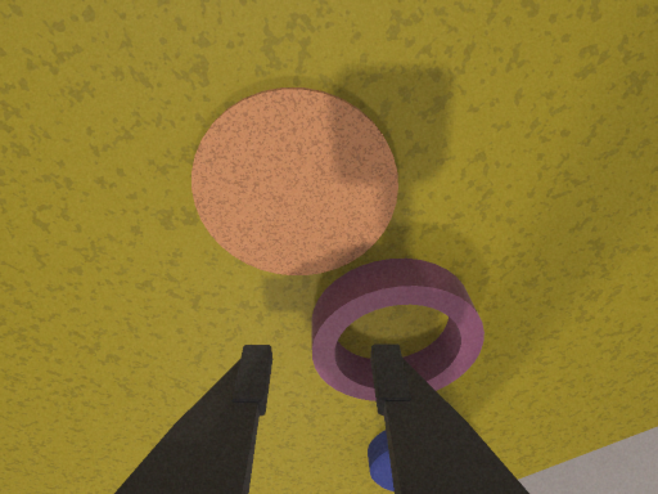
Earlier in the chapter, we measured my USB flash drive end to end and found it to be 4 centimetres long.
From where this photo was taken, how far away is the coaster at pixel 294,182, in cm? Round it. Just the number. 19
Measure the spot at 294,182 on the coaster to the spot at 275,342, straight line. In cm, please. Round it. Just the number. 12
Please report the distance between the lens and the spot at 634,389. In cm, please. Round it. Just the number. 31
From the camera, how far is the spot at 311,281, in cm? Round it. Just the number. 23
